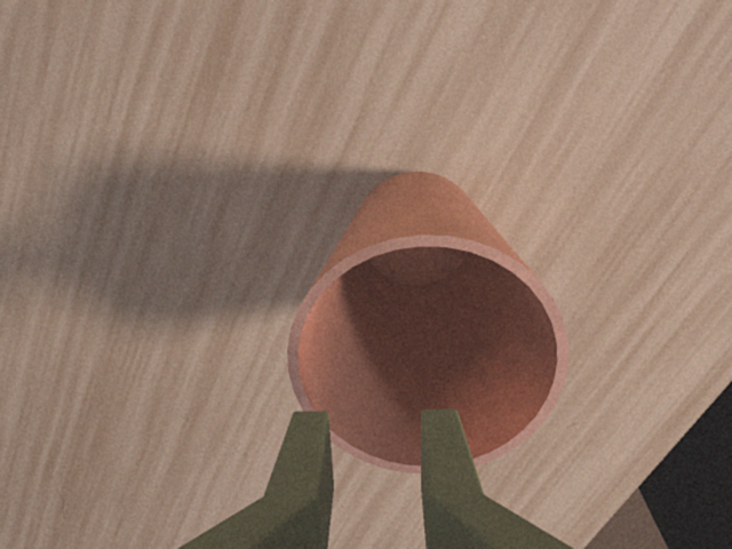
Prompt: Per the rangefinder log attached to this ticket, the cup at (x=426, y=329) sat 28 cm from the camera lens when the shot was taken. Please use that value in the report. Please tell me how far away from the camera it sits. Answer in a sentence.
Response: It's 28 cm.

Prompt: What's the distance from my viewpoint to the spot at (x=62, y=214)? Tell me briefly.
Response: 31.5 cm from the camera.

